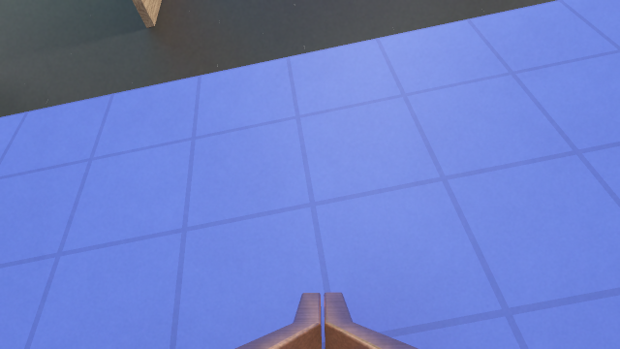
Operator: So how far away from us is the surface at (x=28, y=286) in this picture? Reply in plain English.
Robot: The camera is 158 mm from the surface at (x=28, y=286).
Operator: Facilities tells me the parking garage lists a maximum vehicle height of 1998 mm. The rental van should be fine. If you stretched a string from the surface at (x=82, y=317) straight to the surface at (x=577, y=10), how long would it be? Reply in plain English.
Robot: It comes to 308 mm.
